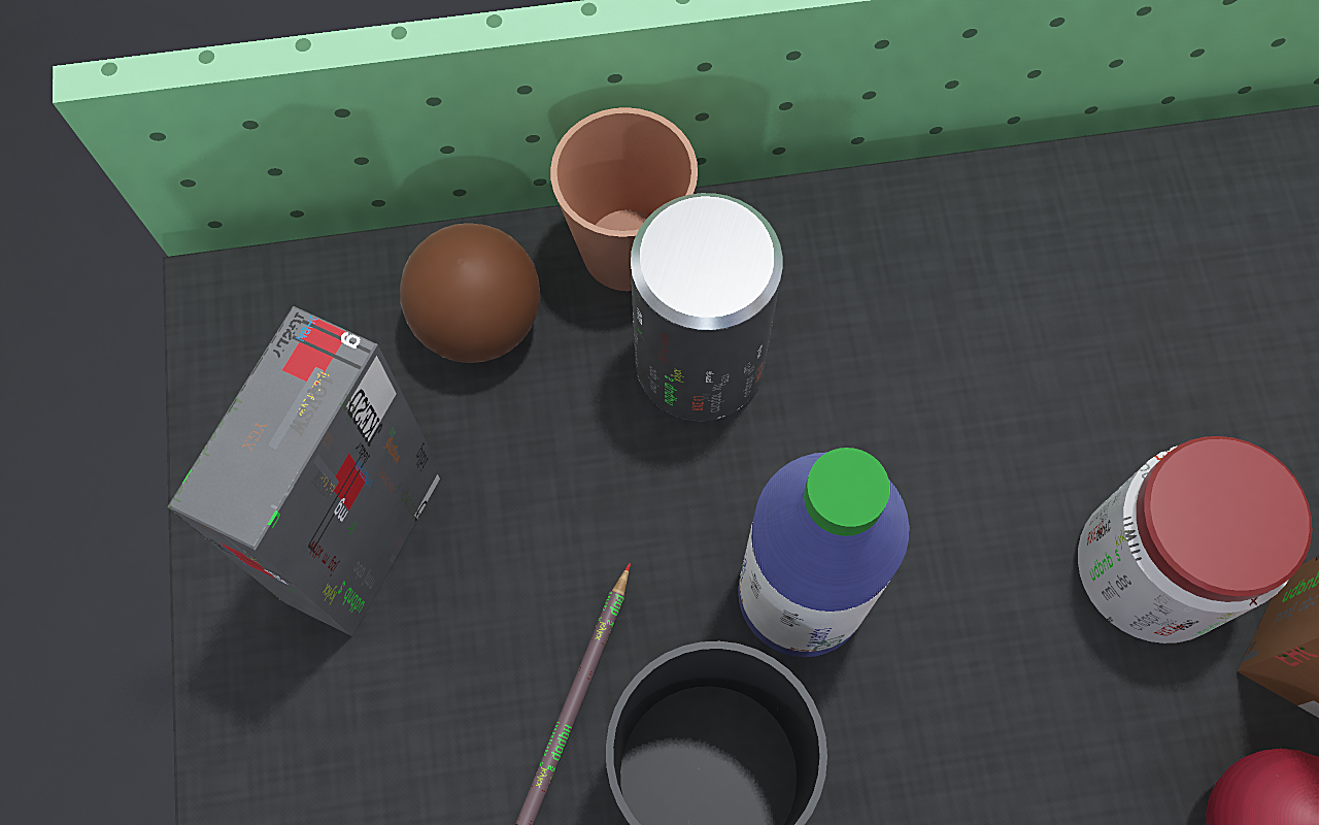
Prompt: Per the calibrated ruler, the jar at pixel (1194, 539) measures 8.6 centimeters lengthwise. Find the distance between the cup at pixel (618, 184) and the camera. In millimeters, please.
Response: 556 mm

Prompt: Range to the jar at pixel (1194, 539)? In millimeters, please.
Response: 448 mm

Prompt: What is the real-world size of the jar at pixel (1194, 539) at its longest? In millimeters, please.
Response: 86 mm

